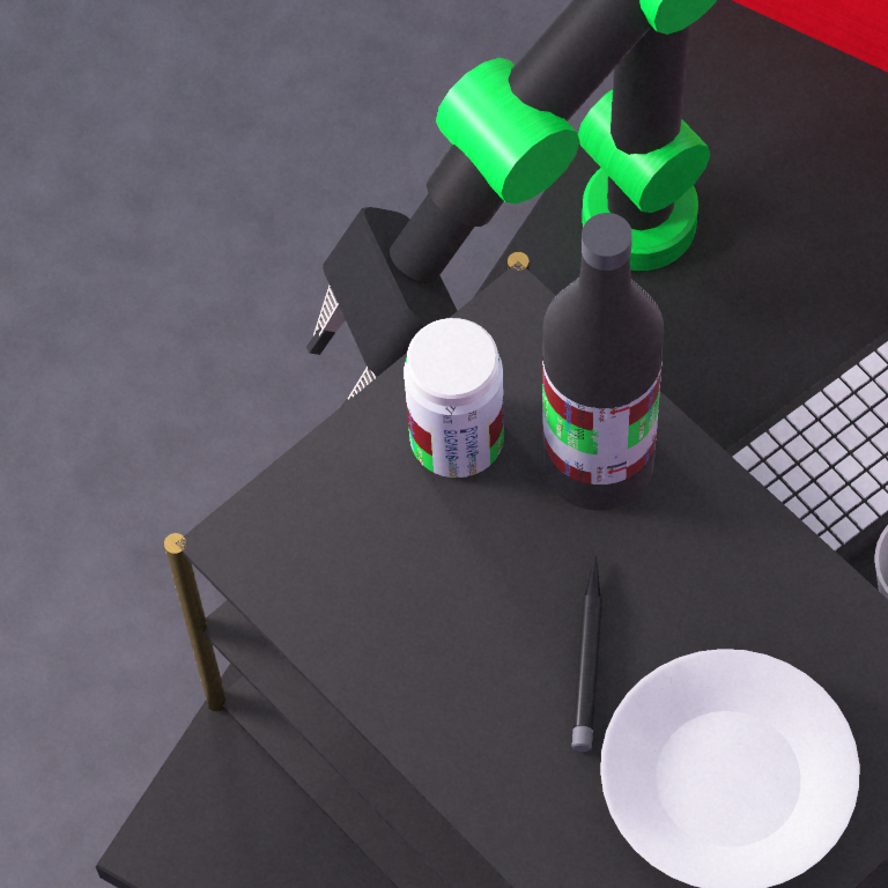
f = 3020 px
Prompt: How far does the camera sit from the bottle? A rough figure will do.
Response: 1.9 m

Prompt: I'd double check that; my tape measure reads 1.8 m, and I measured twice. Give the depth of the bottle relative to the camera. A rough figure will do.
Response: 1.8 m

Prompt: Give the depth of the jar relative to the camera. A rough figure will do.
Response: 1.9 m

